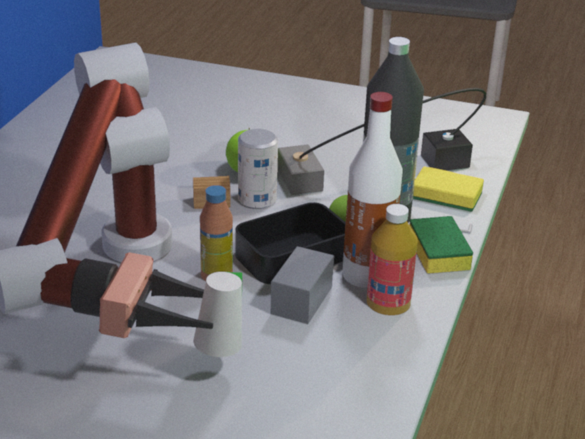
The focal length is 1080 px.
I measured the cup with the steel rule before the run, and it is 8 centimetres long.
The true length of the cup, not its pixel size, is 8 centimetres.
